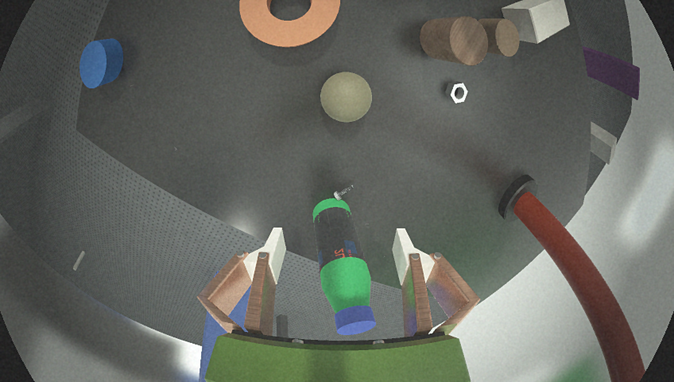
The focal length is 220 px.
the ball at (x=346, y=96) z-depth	14 centimeters
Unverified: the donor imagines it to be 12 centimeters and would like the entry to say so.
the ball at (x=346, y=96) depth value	14 centimeters
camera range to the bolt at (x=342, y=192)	23 centimeters
